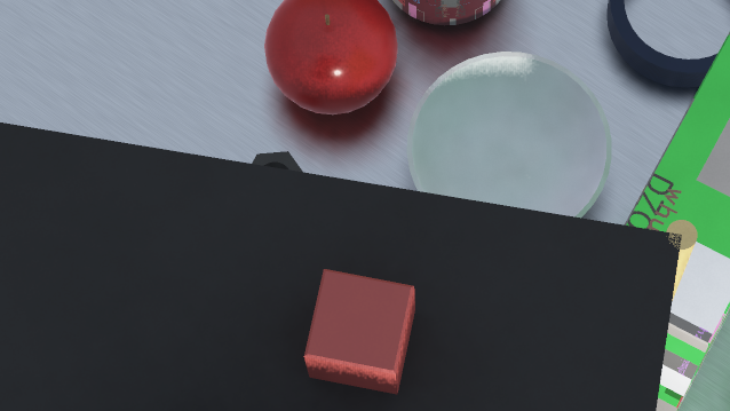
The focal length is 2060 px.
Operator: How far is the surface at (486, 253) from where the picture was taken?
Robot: Its depth is about 67.3 cm.
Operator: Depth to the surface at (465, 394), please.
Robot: It's about 65.8 cm away.
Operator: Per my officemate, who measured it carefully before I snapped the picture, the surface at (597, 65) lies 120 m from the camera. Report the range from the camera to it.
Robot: That 120 m doesn't fit this picture. I'd estimate 124.2 cm.
